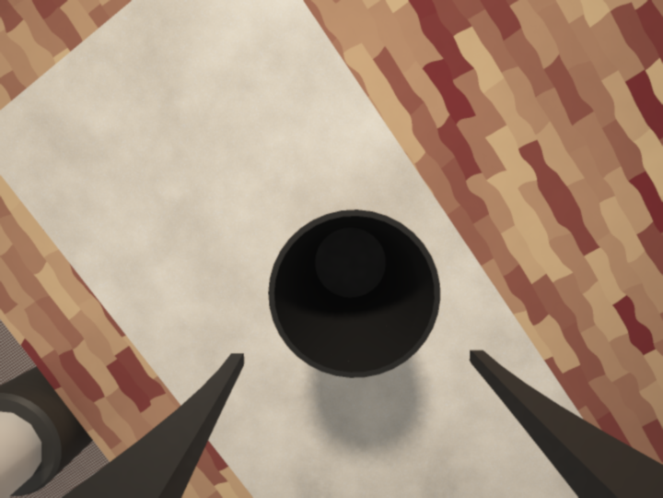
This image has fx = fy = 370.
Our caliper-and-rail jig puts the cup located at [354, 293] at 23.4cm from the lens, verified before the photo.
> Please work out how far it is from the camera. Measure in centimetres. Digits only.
23.4
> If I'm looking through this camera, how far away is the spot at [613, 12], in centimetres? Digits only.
21.2
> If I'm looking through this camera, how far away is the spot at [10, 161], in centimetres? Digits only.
23.4
